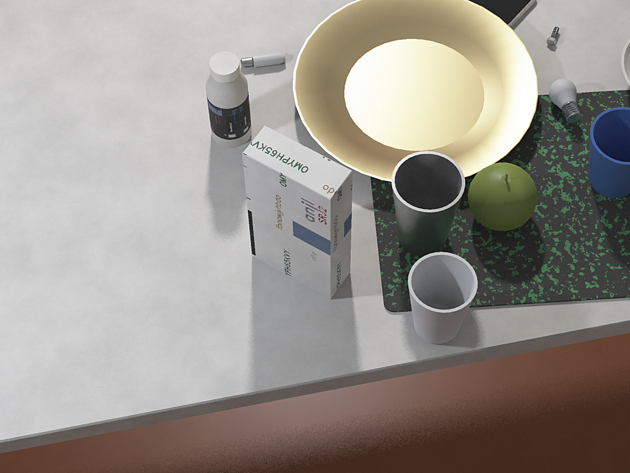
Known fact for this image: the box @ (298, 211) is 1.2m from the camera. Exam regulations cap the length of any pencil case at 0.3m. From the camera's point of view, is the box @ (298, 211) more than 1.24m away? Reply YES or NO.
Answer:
NO
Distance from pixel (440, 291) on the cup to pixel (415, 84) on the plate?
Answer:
0.26m
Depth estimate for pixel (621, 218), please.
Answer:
1.34m
